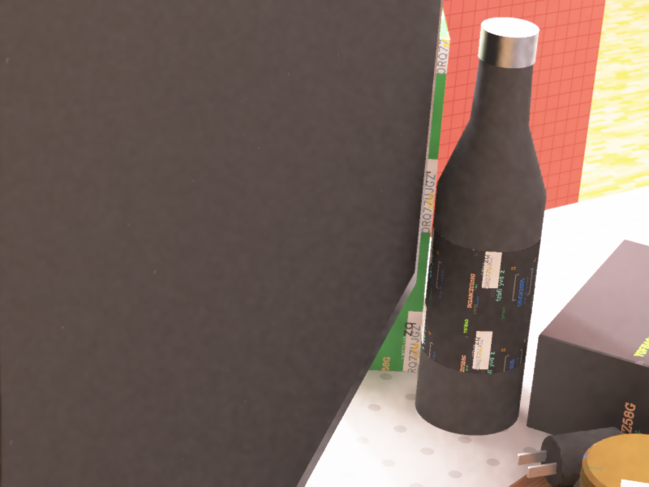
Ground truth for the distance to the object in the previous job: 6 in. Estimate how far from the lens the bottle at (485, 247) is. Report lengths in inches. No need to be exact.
Its depth is about 39 in.
